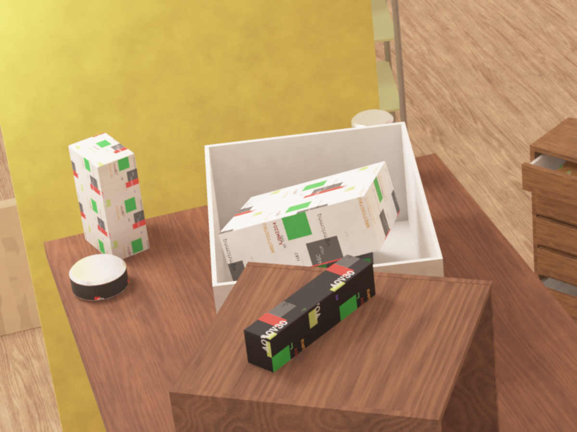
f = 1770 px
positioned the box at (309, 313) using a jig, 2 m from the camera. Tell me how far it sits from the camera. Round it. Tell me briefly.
That's 2 m.
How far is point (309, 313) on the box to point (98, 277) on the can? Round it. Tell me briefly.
I get 0.7 m.
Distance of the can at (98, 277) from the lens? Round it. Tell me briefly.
It's 2.6 m away.
